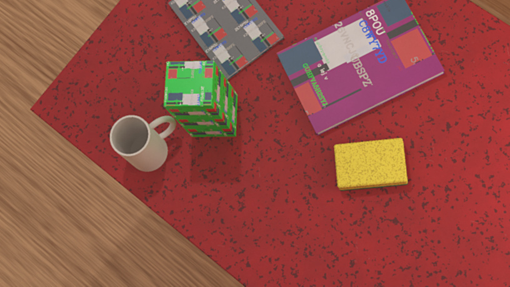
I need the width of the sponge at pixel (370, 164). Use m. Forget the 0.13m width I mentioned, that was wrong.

0.07

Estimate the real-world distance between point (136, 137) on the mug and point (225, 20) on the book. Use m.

0.25

